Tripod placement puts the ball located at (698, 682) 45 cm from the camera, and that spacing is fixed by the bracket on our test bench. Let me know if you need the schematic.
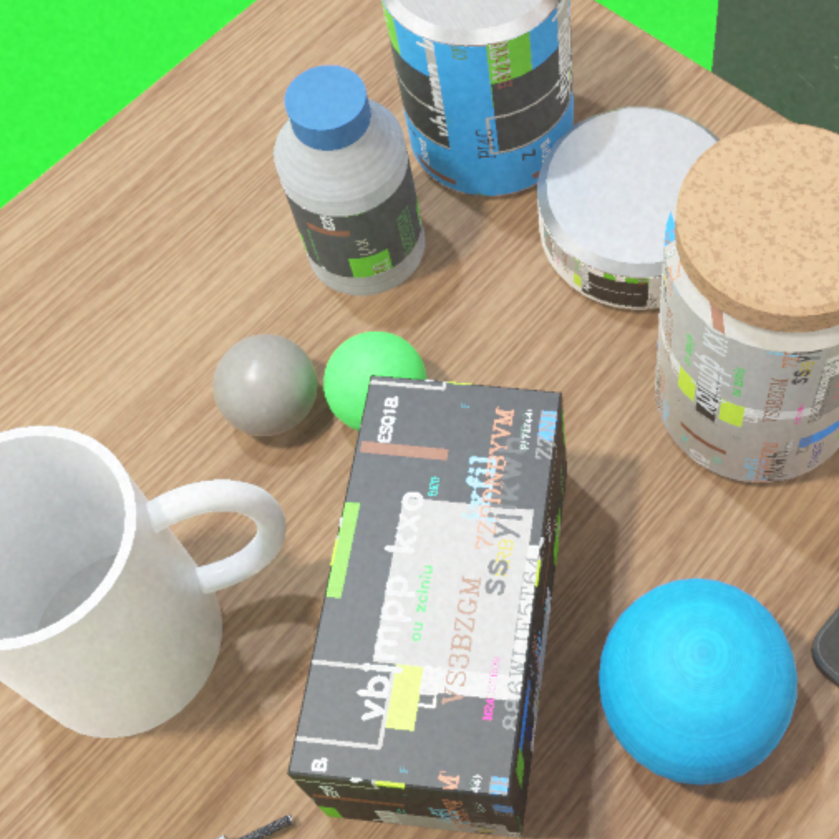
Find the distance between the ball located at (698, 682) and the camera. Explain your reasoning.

Distance from the camera ≈ 45.0 cm (your figure)
No estimate is needed, so the answer is 45.0 cm.
